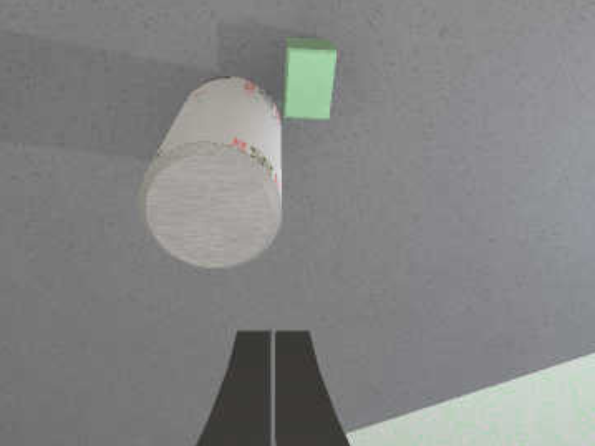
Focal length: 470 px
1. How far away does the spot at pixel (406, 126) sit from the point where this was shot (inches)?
12.8 inches.
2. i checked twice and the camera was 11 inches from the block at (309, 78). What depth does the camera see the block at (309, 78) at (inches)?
11 inches.
